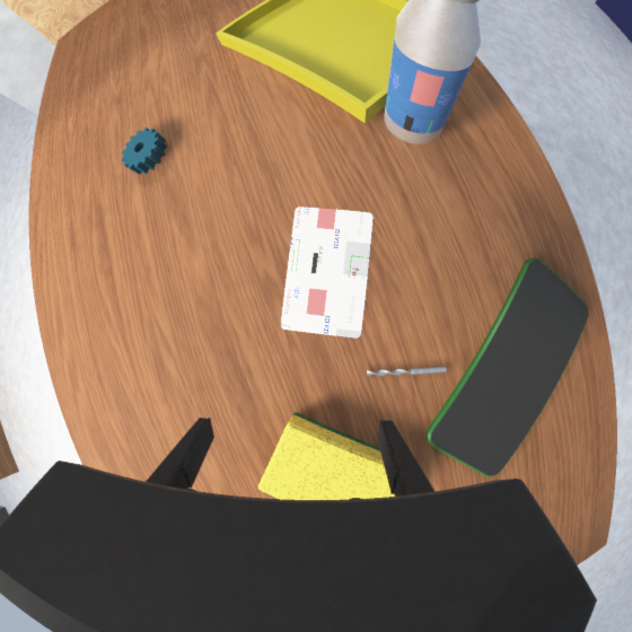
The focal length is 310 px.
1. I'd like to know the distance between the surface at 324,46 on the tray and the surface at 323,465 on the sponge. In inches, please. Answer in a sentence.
They're about 13.3 in apart.
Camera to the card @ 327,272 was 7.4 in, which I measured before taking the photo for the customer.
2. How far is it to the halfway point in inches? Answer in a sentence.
That would be 3.7 in.
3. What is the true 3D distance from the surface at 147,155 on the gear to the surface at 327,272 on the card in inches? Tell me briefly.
Straight line: 6.6 in.
